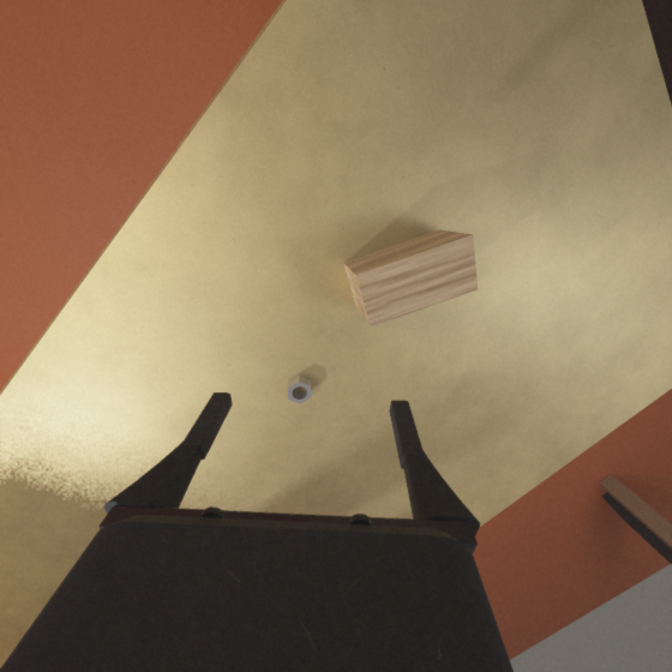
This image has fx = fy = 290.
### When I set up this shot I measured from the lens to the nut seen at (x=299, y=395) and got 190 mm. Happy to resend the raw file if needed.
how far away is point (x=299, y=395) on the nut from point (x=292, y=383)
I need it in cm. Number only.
1.2

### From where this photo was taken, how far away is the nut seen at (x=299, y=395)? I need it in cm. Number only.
19

